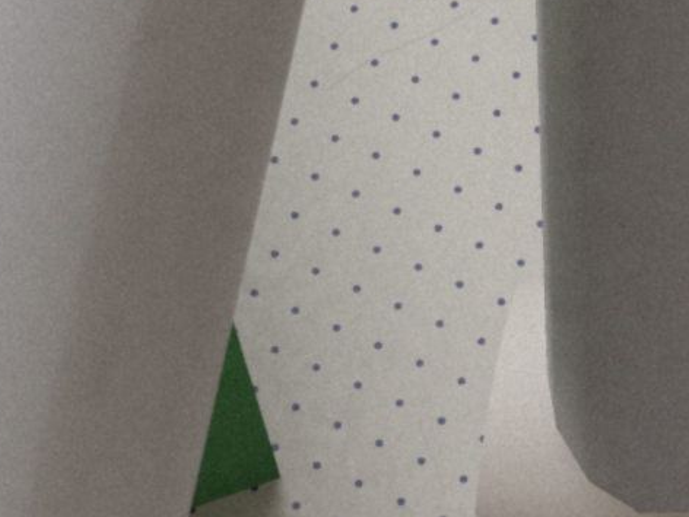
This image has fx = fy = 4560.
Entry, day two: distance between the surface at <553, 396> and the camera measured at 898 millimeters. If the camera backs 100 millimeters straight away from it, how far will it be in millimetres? 998 millimeters
